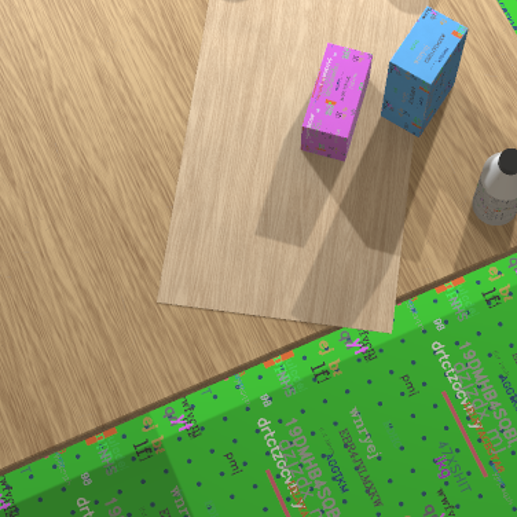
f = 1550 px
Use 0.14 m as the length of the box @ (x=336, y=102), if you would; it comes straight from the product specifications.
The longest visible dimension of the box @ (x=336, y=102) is 0.14 m.
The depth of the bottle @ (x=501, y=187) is 1.87 m.
